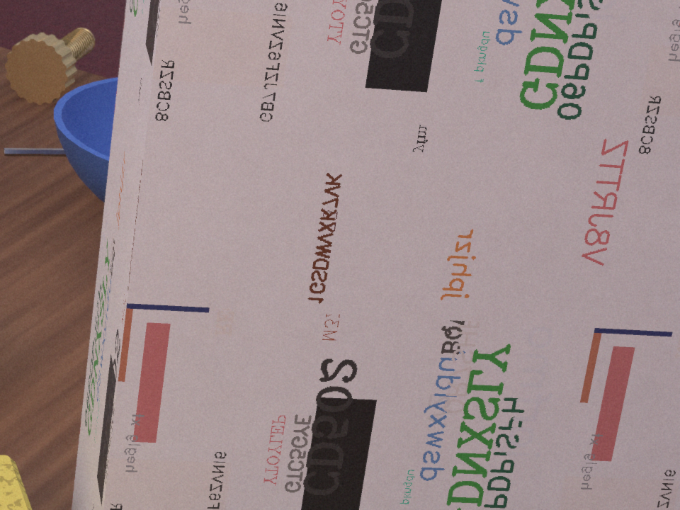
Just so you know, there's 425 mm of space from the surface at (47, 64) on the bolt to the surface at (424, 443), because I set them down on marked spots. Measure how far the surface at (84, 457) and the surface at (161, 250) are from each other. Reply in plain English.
102 mm

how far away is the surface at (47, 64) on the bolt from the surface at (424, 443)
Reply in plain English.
425 mm, as you mentioned.

